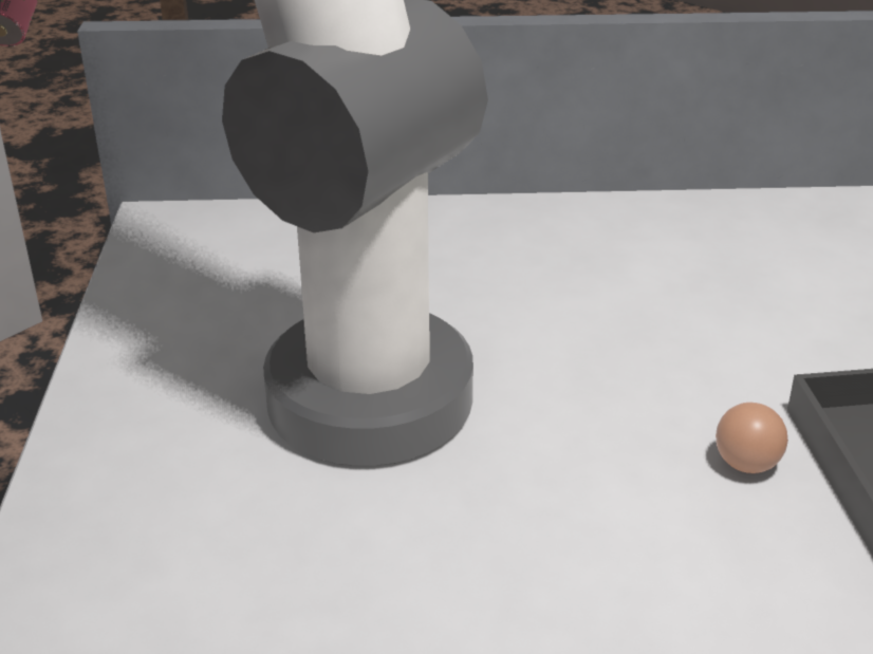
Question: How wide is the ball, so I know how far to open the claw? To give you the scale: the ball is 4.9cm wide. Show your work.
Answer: Real size = 4.9 cm (as stated)
There's nothing to calculate: the width is 4.9 cm.
